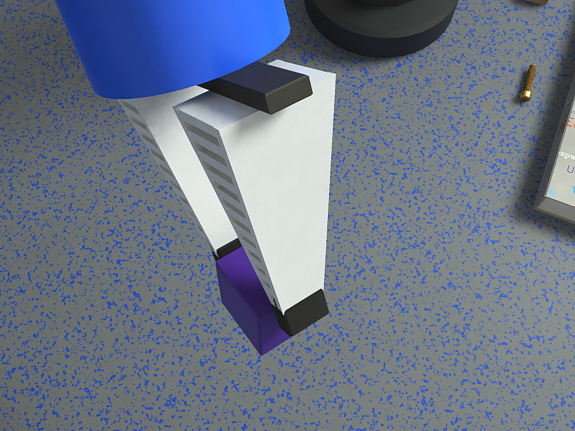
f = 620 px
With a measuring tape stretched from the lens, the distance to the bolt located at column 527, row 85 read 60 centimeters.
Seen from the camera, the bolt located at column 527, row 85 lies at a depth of 60 centimeters.
